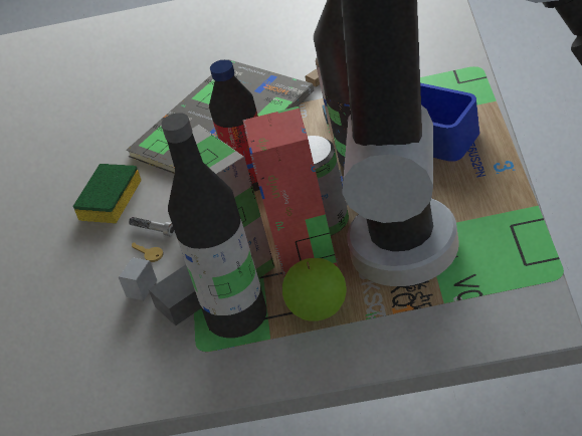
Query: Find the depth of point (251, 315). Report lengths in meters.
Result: In camera coordinates, point (251, 315) has a depth of 1.39 meters.
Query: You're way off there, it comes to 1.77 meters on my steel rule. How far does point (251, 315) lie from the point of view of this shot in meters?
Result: The range from the camera to point (251, 315) is 1.77 meters.
